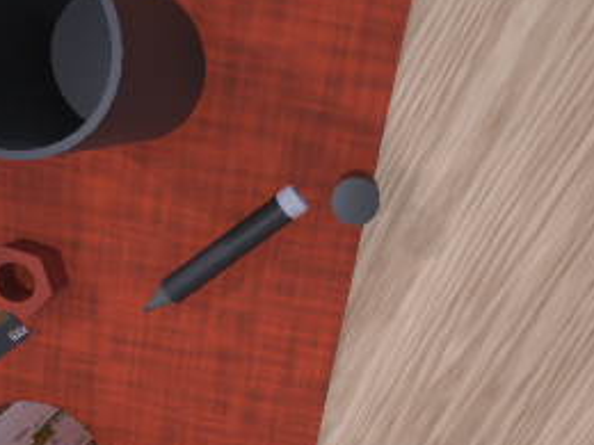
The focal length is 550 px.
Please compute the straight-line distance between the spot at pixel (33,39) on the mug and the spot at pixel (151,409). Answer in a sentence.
As the crow flies, the spot at pixel (33,39) on the mug to the spot at pixel (151,409) is 18.9 centimetres.
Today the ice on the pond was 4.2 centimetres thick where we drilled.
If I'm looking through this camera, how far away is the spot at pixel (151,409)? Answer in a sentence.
The spot at pixel (151,409) is at a depth of 30.3 centimetres.
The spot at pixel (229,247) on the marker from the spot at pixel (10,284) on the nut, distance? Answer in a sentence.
The distance from the spot at pixel (229,247) on the marker to the spot at pixel (10,284) on the nut is 11.5 centimetres.
